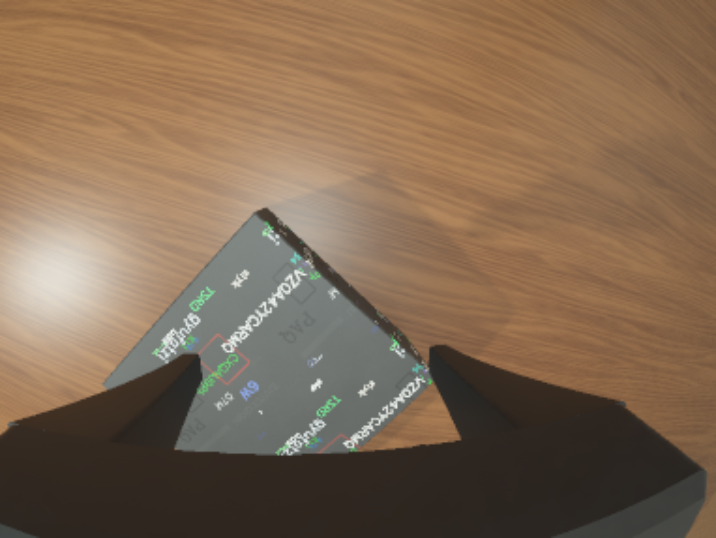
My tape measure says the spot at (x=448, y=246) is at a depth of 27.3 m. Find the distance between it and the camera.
That 27.3 m doesn't fit this picture. I'd estimate 27.3cm.

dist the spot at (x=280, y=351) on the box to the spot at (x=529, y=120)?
approximately 22.6cm

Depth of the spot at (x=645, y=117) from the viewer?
approximately 28.1cm

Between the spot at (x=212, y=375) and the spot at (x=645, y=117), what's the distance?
approximately 37.8cm

